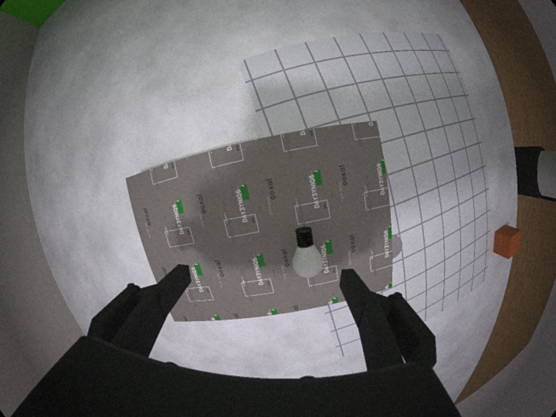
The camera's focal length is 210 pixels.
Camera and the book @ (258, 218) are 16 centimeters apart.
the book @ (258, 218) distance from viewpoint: 16 centimeters
